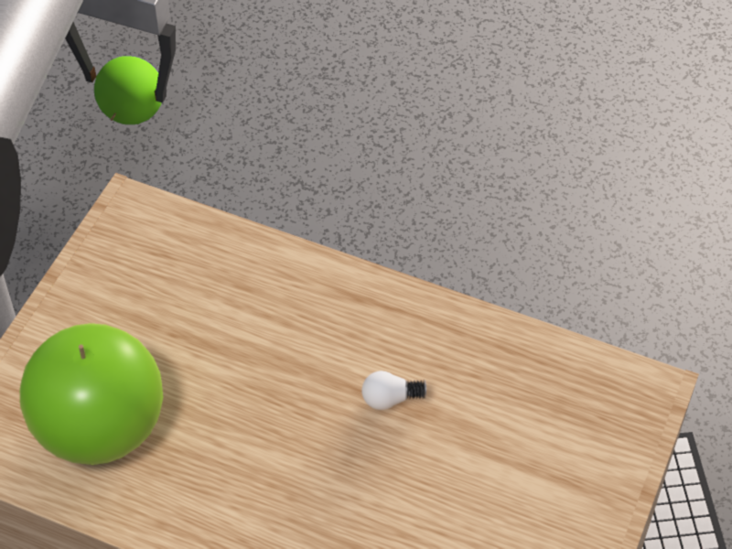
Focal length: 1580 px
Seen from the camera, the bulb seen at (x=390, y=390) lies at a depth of 905 millimetres.
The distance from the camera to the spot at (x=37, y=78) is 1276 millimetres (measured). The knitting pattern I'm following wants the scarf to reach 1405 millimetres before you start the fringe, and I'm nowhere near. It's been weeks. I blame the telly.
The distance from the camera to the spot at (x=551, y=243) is 1857 millimetres.
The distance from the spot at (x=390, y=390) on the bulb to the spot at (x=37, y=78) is 516 millimetres.
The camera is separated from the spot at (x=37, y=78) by 1276 millimetres.
